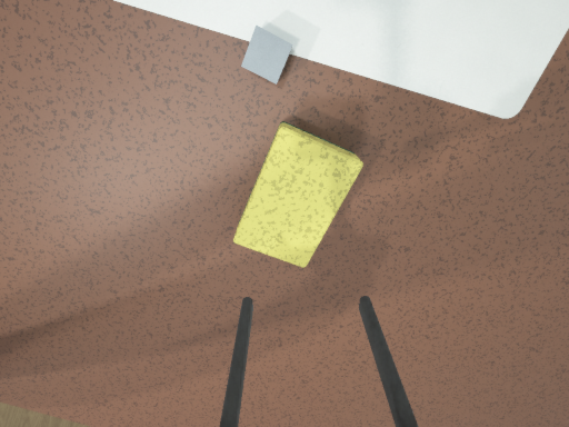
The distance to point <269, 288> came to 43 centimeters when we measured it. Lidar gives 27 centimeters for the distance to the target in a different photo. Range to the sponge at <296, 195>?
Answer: It's 32 centimeters away.
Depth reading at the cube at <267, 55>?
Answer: That's 26 centimeters.
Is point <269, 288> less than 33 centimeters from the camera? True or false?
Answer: False.
